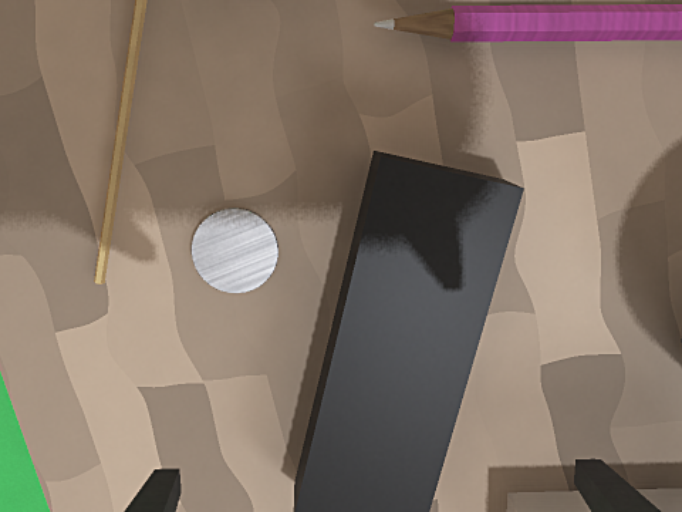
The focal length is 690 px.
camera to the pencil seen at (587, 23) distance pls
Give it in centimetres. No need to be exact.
17cm

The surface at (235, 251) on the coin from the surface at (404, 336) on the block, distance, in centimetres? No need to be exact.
5cm

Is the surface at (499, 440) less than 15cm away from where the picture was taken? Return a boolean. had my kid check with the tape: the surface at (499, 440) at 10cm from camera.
true

